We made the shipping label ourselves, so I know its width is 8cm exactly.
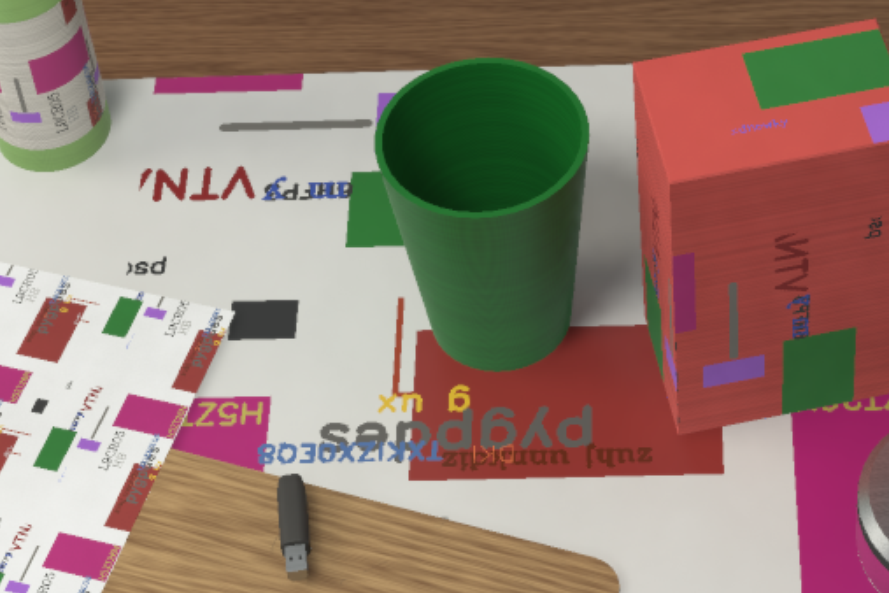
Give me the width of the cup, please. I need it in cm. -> about 7.6cm
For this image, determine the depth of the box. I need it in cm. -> about 103.9cm
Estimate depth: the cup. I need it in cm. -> about 115.1cm
